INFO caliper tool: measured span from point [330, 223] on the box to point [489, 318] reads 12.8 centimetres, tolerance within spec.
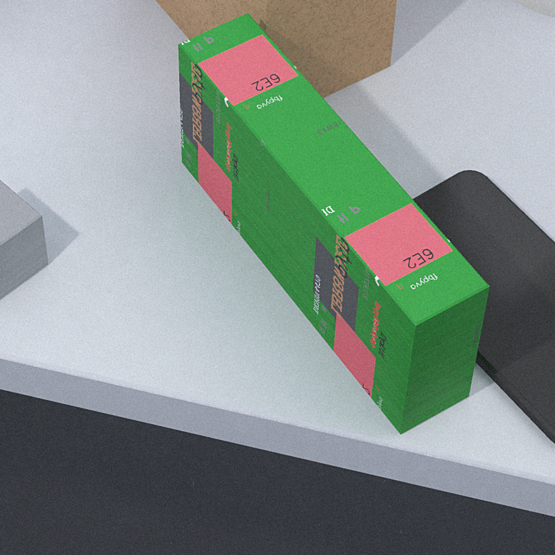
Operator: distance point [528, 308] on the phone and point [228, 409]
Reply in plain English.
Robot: 17.4 centimetres
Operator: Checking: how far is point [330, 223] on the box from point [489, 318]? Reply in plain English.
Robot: It's 12.8 centimetres.
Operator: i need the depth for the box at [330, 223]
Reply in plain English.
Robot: Depth: 93.8 centimetres.
